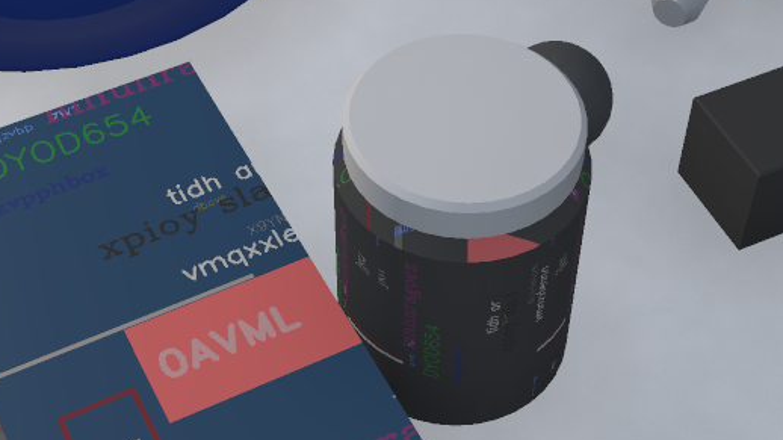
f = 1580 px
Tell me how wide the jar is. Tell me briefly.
The jar: about 74 mm.
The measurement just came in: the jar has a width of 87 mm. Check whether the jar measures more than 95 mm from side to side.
No
